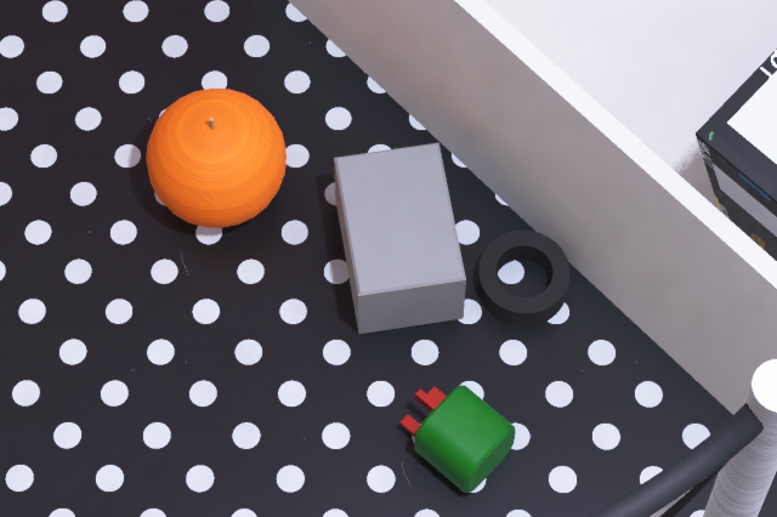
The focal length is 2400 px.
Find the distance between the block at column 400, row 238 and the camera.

About 132 cm

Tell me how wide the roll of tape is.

About 5 cm

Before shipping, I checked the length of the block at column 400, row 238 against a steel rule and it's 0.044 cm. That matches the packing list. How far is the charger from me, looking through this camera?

About 128 cm

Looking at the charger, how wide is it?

About 6 cm

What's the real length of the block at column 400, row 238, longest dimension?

It looks closer to 10 cm, so I'd double-check that 0.044 cm.

